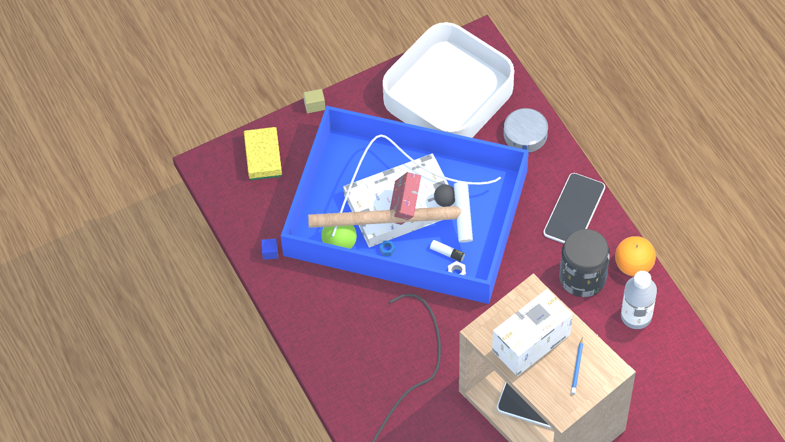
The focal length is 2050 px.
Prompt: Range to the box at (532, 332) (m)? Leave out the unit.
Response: 3.43

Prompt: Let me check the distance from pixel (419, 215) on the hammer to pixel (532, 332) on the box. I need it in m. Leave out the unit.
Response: 0.48

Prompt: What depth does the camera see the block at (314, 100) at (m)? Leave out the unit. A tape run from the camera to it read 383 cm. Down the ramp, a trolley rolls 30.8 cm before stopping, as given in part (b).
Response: 3.83

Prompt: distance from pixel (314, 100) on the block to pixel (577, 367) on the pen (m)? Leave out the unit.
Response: 0.82

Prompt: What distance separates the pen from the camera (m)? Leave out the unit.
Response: 3.32

